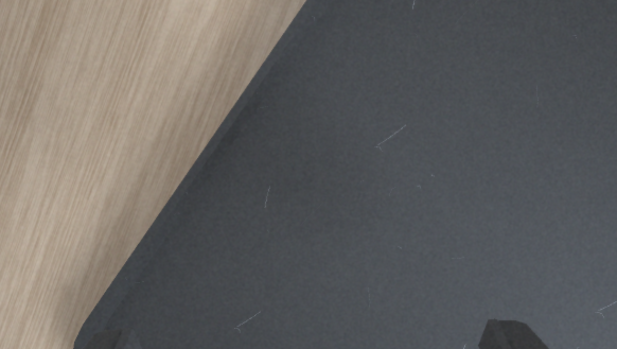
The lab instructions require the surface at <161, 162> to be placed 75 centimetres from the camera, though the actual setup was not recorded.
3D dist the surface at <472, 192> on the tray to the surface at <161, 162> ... 12.3 centimetres
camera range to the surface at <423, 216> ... 13.4 centimetres
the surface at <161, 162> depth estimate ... 15.9 centimetres
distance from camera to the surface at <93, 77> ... 16.5 centimetres
